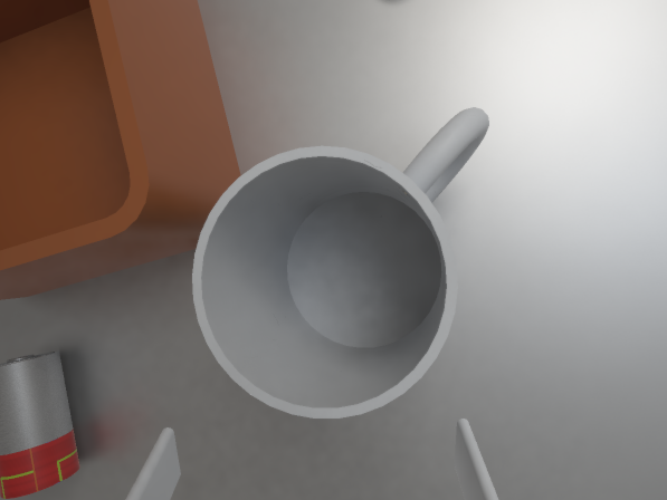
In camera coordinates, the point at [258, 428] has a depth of 23 cm.
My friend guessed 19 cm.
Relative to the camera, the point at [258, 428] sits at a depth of 23 cm.
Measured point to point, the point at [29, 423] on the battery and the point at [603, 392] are 26.2 cm apart.
